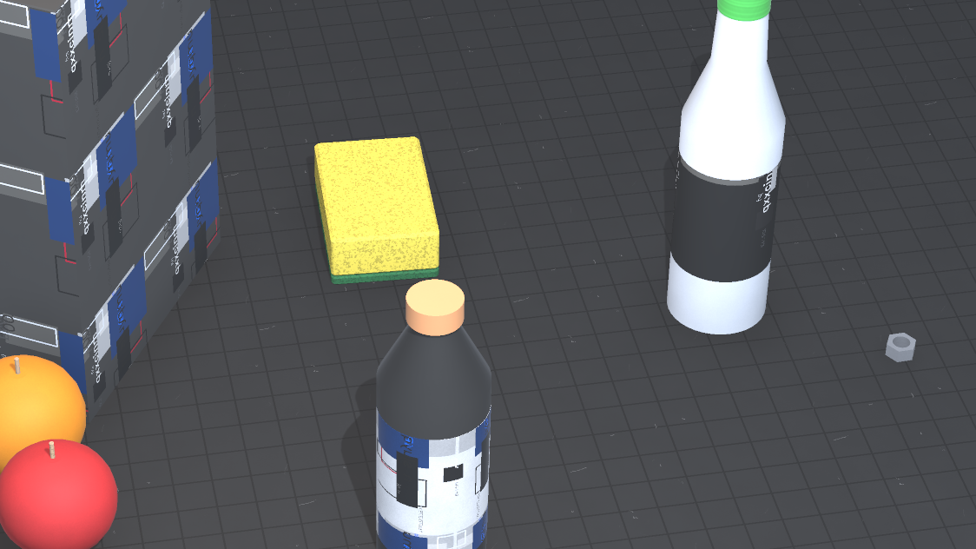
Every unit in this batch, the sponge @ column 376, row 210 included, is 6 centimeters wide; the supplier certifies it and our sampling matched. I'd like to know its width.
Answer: 6 centimeters
